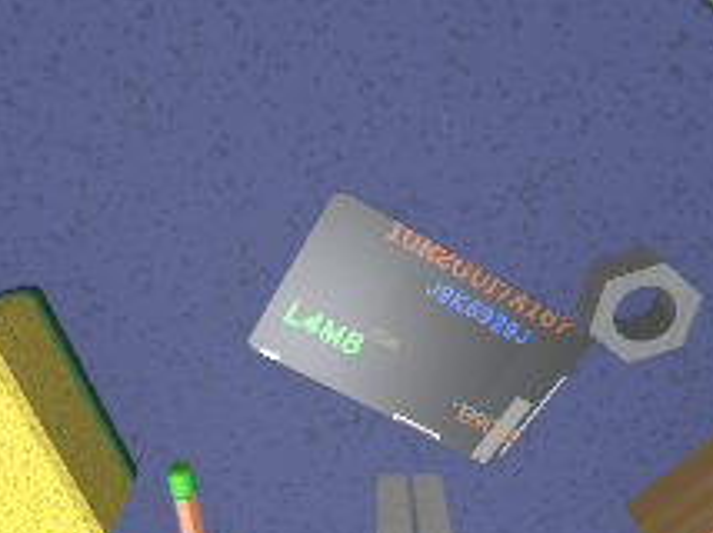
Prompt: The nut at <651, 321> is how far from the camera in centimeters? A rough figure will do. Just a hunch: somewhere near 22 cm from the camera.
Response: About 19 cm.

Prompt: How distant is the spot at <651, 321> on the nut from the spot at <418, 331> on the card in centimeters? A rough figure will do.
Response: Roughly 6 cm.

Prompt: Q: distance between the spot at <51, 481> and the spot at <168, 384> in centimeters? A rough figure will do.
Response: It's about 4 cm.

